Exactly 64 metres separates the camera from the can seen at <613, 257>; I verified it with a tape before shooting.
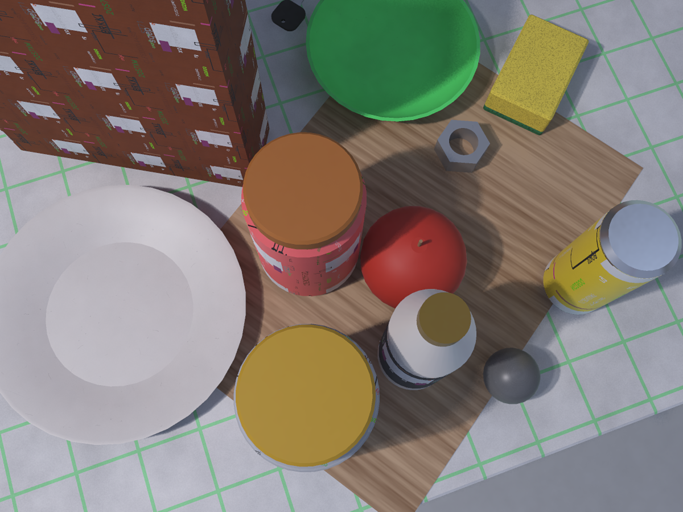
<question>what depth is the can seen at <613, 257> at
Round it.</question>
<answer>That 64 metres doesn't fit this picture. I'd estimate 0.45 metres.</answer>
